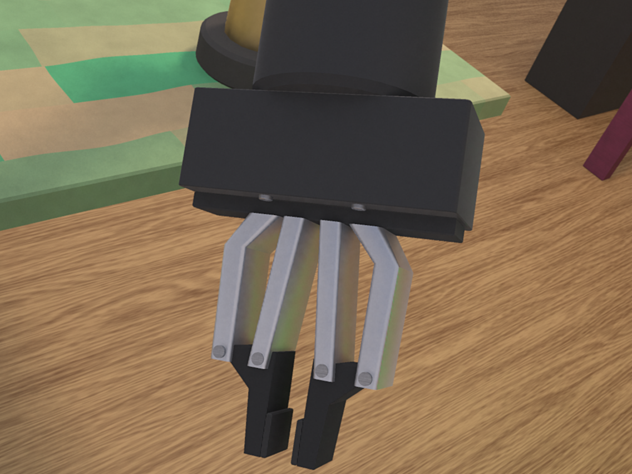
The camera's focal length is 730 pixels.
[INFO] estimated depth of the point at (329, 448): 255 millimeters
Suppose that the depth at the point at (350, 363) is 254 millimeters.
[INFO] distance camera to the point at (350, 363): 254 millimeters
